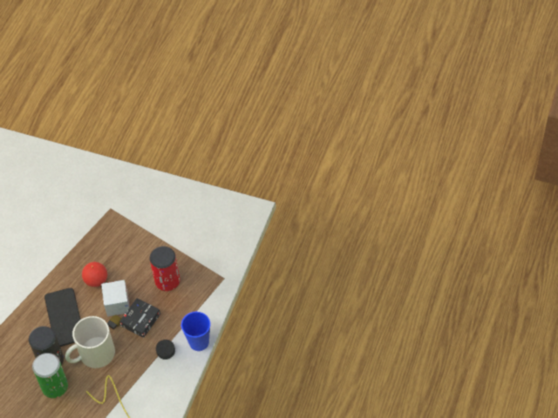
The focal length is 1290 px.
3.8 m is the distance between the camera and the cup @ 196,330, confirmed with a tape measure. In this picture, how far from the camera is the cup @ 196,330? 3.8 m
